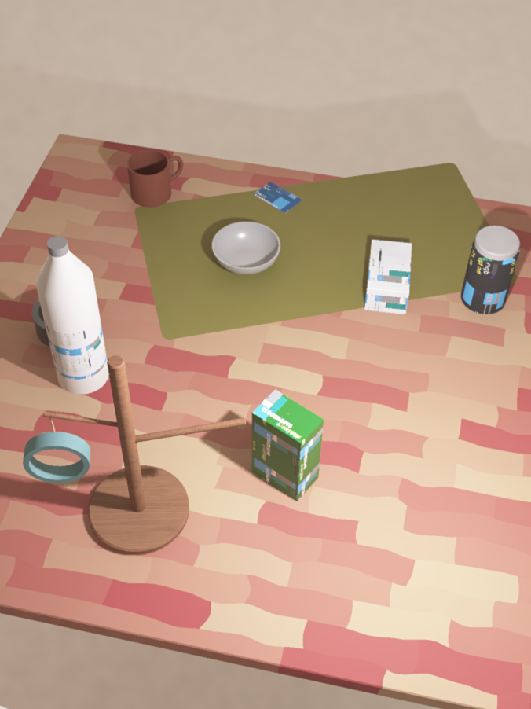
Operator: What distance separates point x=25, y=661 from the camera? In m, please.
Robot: ~2.3 m
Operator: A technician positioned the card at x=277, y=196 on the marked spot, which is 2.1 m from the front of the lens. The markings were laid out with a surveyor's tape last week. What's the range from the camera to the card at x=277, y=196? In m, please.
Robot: 2.1 m
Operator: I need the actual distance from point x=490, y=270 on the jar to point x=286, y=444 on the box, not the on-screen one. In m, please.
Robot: ~0.5 m
